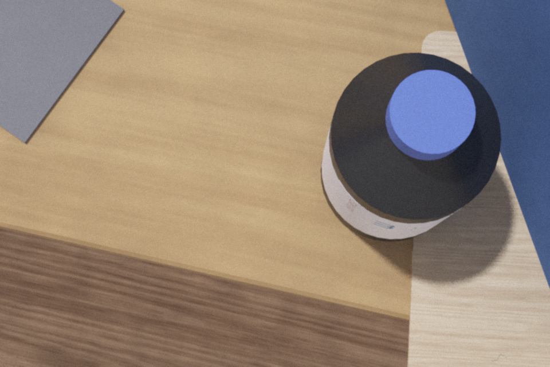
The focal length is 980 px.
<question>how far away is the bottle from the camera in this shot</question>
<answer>34.2 centimeters</answer>
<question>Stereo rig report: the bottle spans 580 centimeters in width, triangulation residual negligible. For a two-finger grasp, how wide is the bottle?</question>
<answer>About 6.5 centimeters, going by the photo. Is 580 centimeters a typo?</answer>
